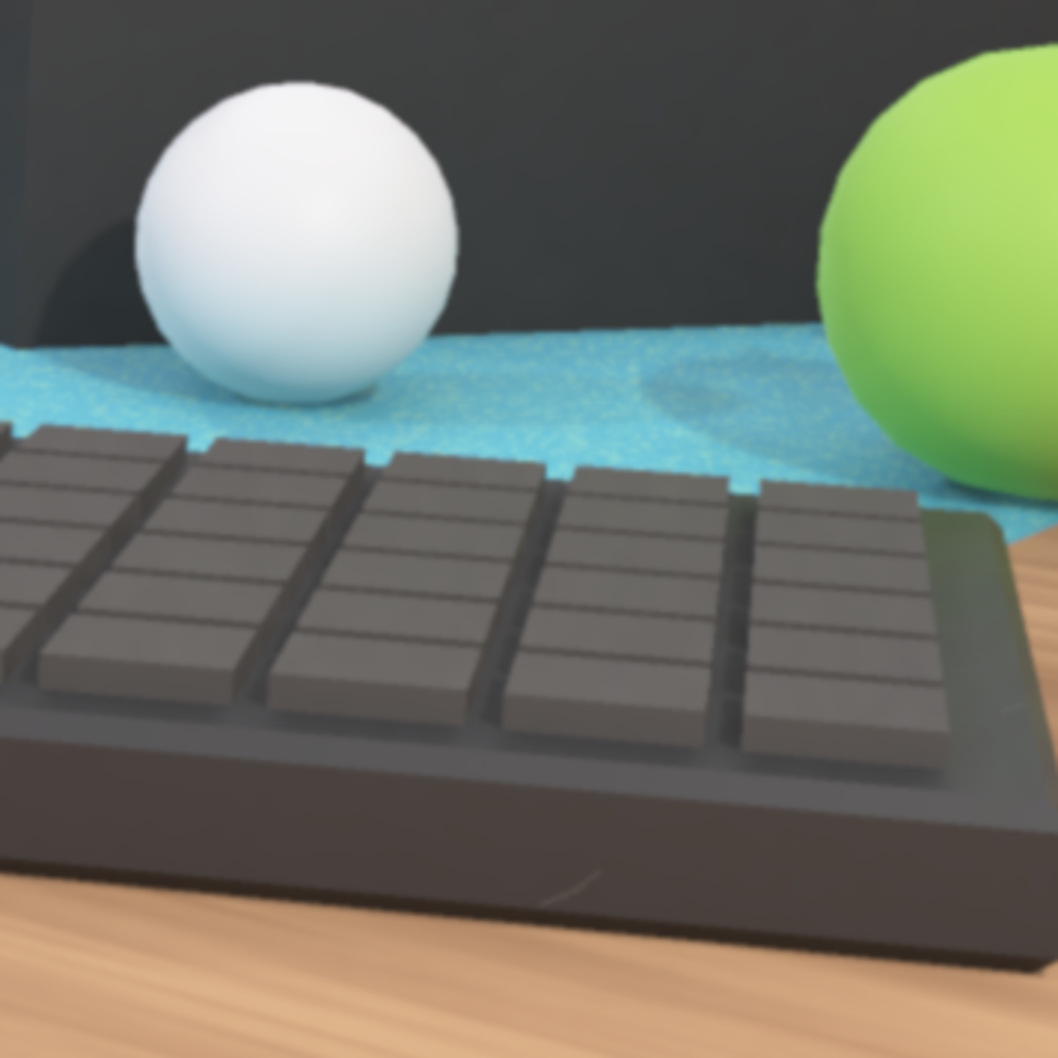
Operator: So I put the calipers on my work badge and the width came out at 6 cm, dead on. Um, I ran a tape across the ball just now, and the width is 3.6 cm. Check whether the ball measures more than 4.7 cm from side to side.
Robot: Nope
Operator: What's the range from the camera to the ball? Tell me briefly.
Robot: Depth: 48.9 cm.
